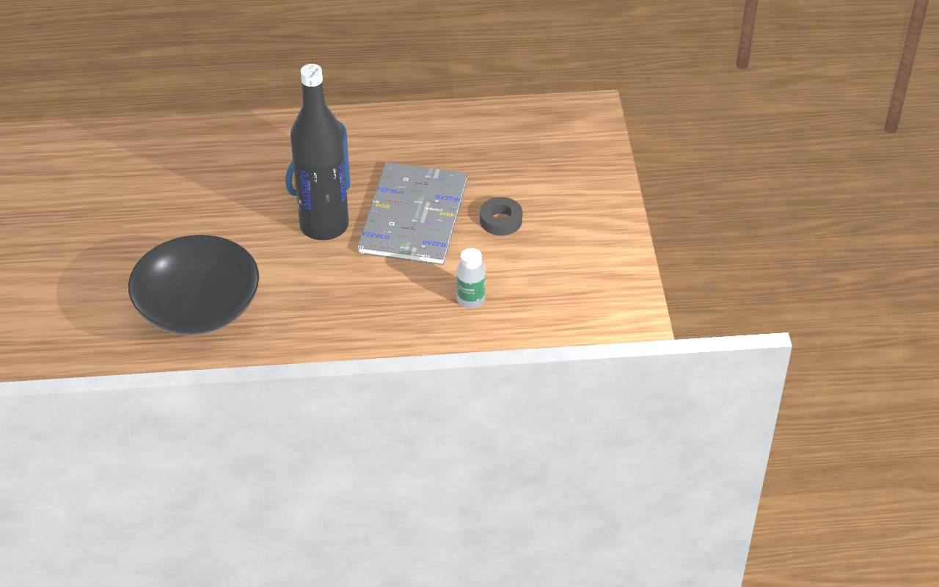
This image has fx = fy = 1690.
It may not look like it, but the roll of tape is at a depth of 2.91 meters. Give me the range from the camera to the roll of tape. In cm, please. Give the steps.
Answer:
Depth = 291.0 cm (from the question)
There's nothing to calculate: the depth is 291.0 cm.
